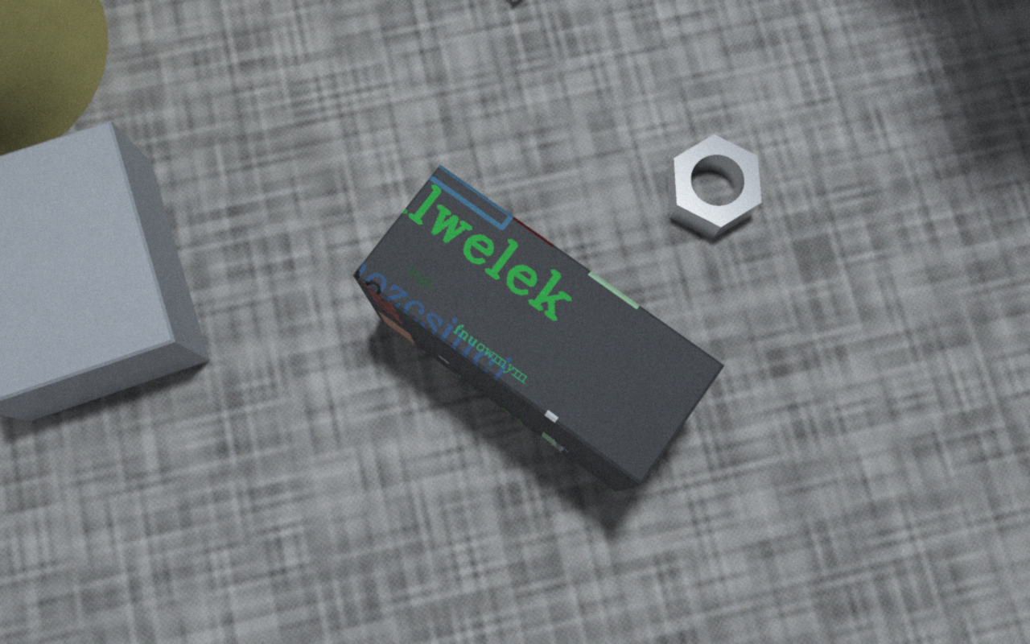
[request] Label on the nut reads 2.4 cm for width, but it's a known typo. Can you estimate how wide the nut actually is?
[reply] 2.9 cm
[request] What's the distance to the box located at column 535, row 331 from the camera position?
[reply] 24.8 cm
